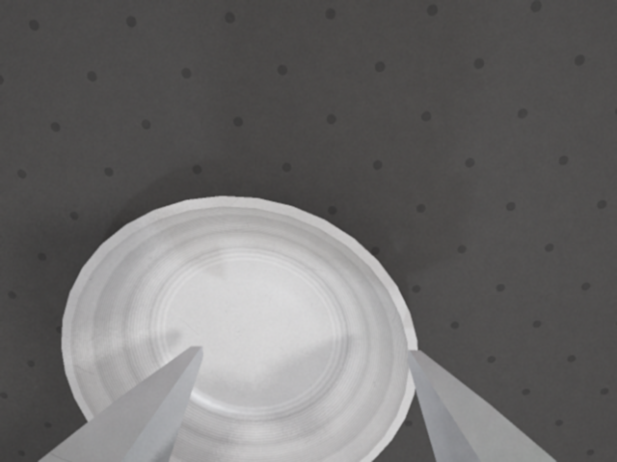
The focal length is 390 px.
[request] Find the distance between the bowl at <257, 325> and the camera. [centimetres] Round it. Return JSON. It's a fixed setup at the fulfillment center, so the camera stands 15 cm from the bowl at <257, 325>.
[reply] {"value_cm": 15}
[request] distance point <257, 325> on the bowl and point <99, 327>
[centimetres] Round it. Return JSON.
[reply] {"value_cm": 6}
